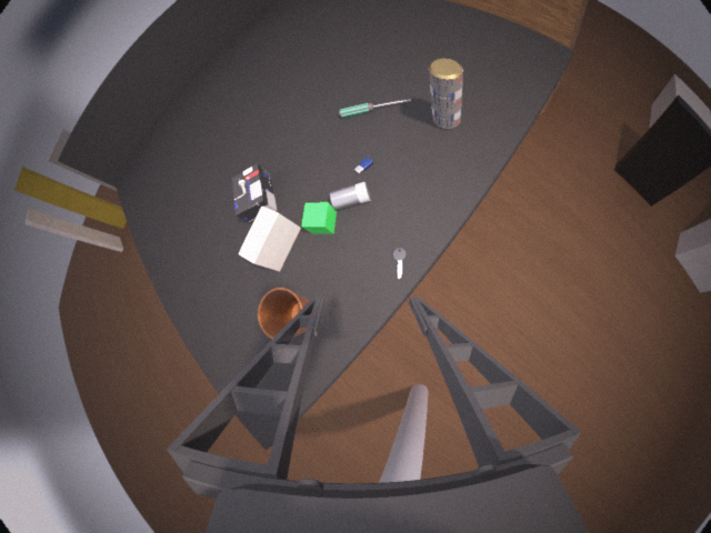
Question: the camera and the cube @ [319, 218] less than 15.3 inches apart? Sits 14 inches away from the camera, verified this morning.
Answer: yep

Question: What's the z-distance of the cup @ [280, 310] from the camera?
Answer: 13.9 inches

